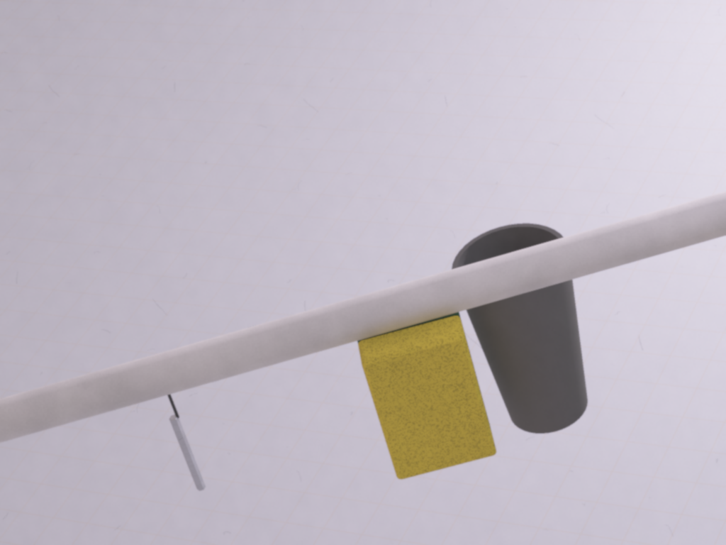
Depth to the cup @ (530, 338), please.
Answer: 123.2cm
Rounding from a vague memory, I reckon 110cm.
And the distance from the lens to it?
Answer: 123.2cm
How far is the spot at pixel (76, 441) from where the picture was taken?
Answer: 184.1cm
